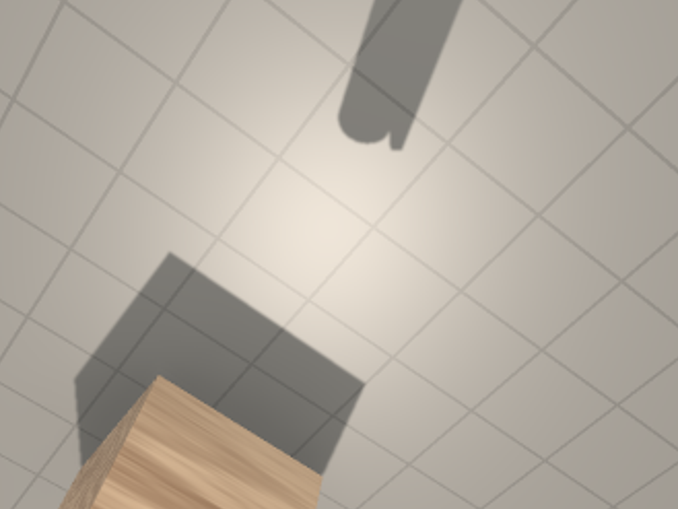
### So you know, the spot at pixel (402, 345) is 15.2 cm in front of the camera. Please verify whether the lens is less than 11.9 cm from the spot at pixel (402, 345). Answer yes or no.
No.

